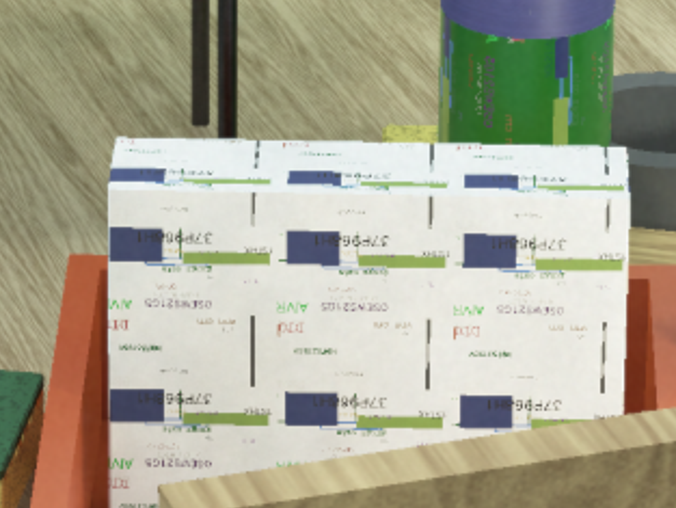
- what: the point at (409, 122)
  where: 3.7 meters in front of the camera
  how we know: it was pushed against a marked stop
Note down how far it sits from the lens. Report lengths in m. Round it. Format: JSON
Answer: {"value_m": 3.7}
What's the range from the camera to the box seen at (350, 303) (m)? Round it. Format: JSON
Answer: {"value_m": 3.1}
